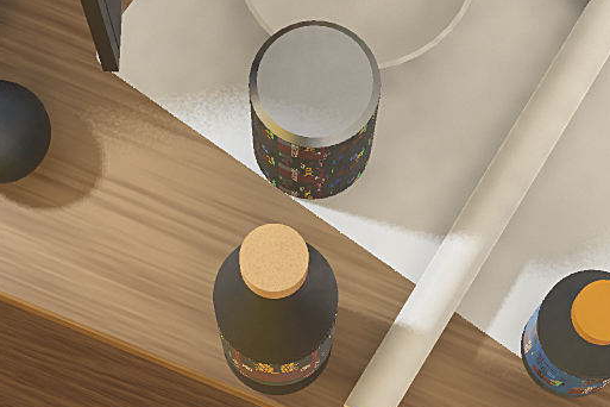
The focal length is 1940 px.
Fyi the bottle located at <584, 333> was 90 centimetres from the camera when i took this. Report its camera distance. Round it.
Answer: 90 centimetres
